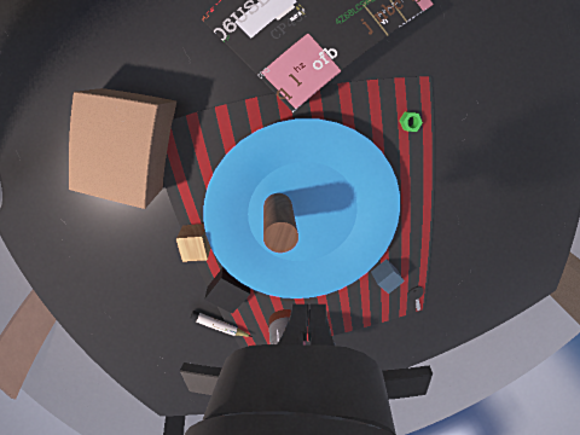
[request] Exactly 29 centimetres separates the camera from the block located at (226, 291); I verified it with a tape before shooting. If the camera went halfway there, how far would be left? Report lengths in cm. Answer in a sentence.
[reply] Going by the figure you gave, it's 14.5 centimetres.
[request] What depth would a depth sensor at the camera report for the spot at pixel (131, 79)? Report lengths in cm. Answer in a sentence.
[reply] The spot at pixel (131, 79) sits 20.9 centimetres from the camera.
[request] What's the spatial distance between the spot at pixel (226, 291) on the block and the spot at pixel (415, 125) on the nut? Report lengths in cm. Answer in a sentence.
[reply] The Euclidean distance from the spot at pixel (226, 291) on the block to the spot at pixel (415, 125) on the nut measures 25.8 centimetres.
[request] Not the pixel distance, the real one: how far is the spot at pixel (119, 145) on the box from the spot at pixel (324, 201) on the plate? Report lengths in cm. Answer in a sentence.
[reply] A straight line from the spot at pixel (119, 145) on the box to the spot at pixel (324, 201) on the plate would be 19.4 centimetres long.
